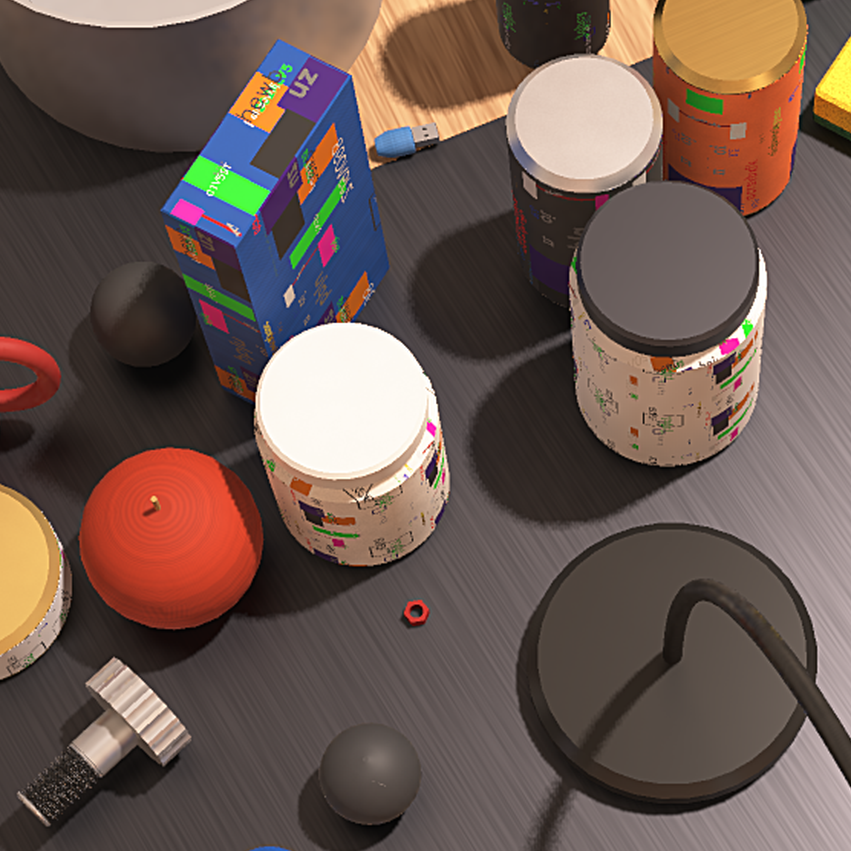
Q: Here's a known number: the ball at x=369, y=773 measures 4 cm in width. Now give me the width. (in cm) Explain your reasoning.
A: Real span = 4.0 cm, as given
No estimate is needed, so the answer is 4.0 cm.
